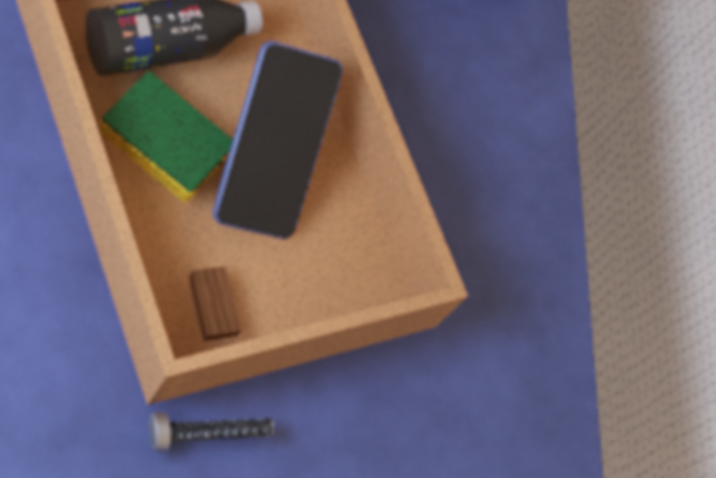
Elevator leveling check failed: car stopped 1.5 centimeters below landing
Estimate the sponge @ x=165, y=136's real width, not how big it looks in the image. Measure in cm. About 7 centimeters.
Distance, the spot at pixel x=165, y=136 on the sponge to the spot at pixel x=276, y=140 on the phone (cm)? About 9.3 centimeters.
